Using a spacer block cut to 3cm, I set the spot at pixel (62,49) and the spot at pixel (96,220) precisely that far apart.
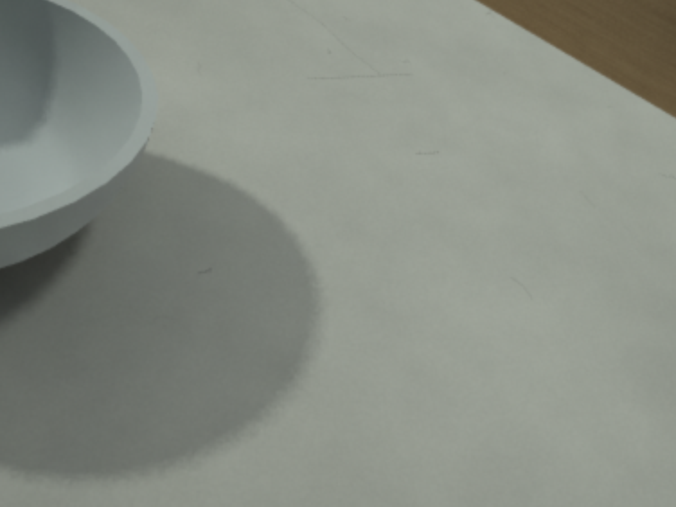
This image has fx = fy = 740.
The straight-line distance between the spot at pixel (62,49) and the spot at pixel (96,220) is 3cm.
